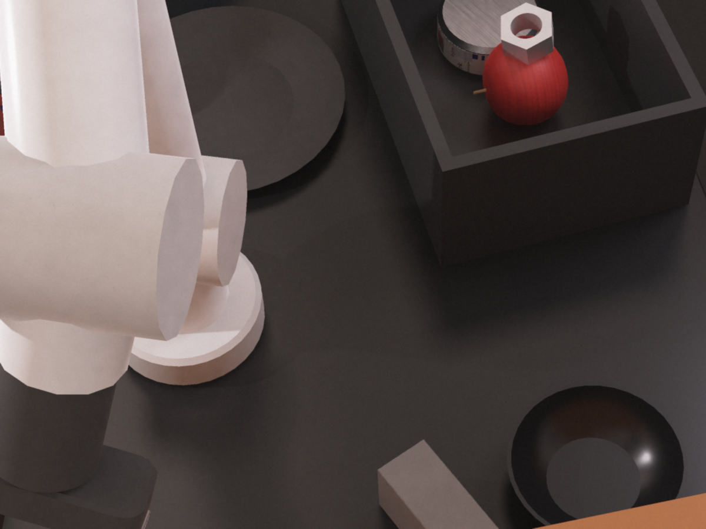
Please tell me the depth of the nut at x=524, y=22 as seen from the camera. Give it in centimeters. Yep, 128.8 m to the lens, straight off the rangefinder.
128.8 m can't be right. It looks like about 128.8 cm.
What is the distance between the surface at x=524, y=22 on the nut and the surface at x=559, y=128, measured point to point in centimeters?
~9.6 cm
